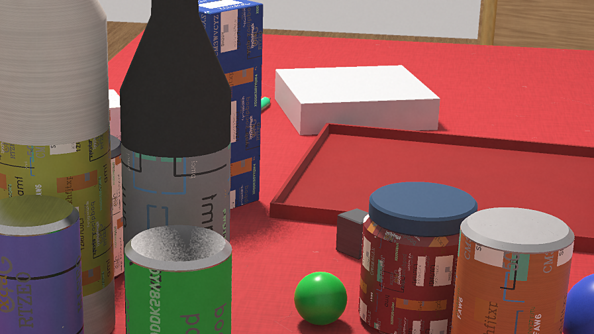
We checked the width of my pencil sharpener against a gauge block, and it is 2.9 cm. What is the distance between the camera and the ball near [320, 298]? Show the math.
Physical span ~ 3.9 cm
Endpoints: (294, 298), (346, 298)
Span in pixels = 346 - 294 = 52 px
Focal length ~ 1210 px
Distance = focal length * physical span / span in pixels = 1210 * 3.9 / 52 = 90.8 cm
